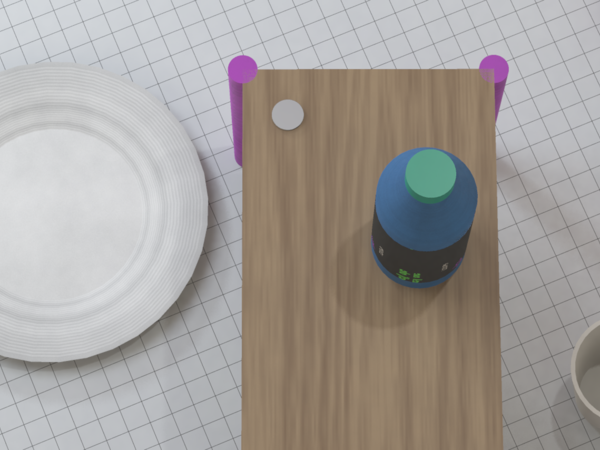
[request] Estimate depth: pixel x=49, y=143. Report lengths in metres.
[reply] That's 1.88 m.
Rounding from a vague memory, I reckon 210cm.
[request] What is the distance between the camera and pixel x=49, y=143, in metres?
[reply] Estimated at 1.88 m.
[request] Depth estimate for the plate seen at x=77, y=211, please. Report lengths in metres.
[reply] I'd estimate 1.86 m.
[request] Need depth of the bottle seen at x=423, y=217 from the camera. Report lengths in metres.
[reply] Roughly 1.53 m.
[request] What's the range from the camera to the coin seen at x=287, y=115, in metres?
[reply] It's roughly 1.68 m from the lens.
